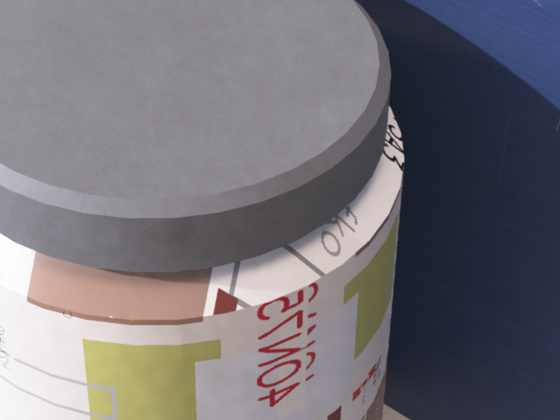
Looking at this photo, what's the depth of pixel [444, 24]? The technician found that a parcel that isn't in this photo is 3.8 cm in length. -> 28.1 cm
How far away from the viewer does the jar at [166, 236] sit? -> 23.5 cm
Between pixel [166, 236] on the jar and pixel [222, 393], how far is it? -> 3.4 cm
